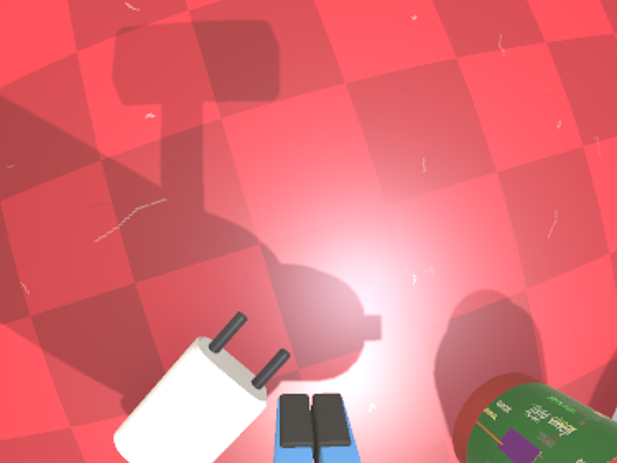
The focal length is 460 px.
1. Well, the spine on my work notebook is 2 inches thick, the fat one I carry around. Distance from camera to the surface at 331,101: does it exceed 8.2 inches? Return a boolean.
false
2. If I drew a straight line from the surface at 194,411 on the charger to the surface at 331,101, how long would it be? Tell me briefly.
approx 4.6 inches
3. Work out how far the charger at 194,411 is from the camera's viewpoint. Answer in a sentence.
Its depth is about 5.2 inches.
